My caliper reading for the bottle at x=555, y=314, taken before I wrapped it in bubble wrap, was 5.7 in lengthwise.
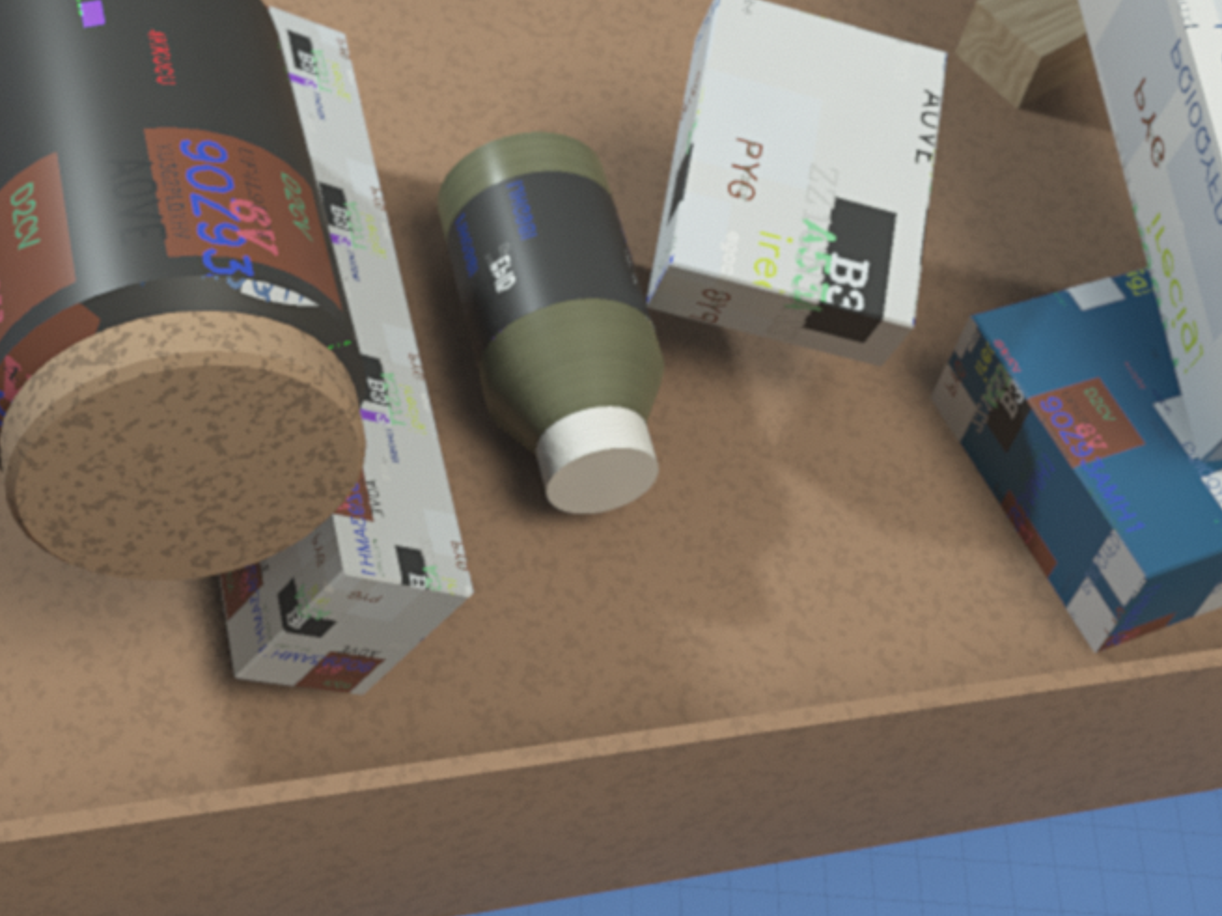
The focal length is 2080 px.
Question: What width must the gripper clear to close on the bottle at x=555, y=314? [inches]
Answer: about 2.5 in

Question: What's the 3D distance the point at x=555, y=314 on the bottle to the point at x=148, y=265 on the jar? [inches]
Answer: about 7.4 in

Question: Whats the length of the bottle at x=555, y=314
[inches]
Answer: 5.7 in

